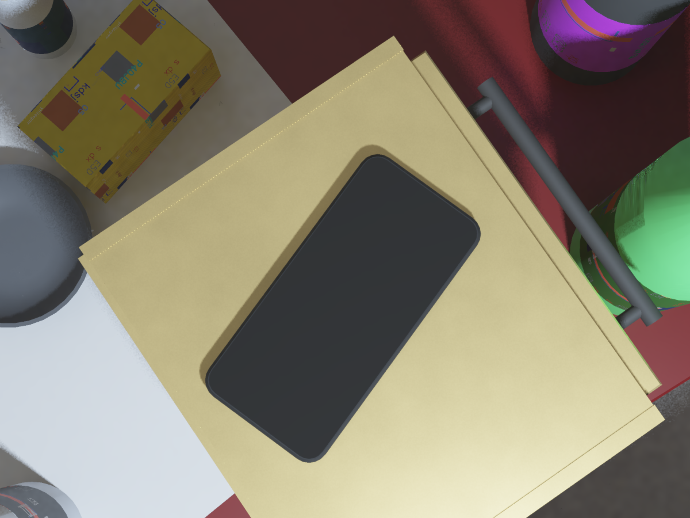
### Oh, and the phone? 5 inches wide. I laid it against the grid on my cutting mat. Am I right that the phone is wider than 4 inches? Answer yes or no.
Yes.

